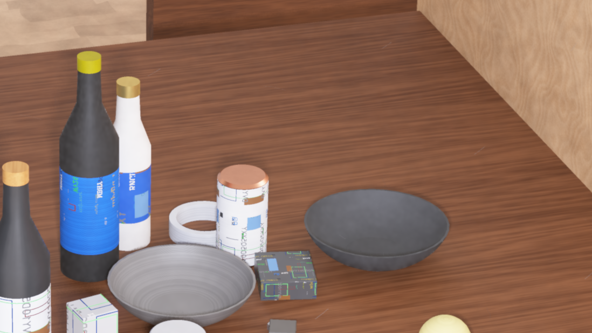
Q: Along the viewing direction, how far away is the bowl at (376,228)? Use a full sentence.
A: In camera coordinates, the bowl at (376,228) has a depth of 3.46 meters.
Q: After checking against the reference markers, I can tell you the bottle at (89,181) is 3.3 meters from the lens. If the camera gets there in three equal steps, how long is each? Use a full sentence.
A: Going by the figure you gave, it's 1.1 meters.
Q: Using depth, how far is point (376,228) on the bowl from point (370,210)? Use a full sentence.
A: Point (376,228) on the bowl and point (370,210) are 0.03 meters apart.
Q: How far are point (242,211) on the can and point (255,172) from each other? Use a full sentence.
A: The Euclidean distance from point (242,211) on the can to point (255,172) measures 0.06 meters.
